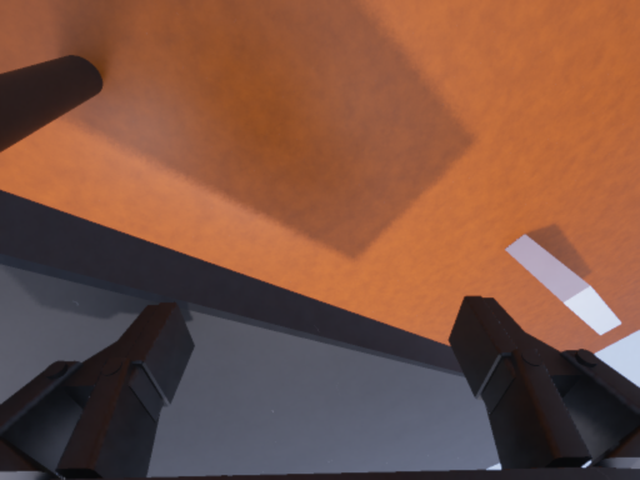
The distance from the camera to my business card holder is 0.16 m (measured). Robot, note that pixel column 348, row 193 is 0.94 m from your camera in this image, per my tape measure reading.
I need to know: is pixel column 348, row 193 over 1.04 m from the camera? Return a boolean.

false

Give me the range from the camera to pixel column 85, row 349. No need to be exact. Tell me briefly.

The camera is 0.1 m from pixel column 85, row 349.

